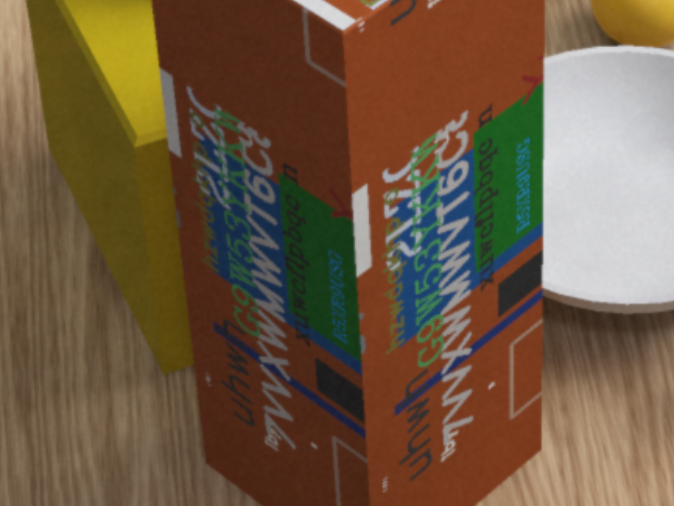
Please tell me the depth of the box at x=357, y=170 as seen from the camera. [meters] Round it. Roughly 0.73 meters.
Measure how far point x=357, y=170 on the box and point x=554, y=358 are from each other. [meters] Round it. Roughly 0.2 meters.
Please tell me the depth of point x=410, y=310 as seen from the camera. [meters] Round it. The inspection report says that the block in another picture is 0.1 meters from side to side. Roughly 0.78 meters.
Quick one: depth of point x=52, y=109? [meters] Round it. Roughly 0.96 meters.
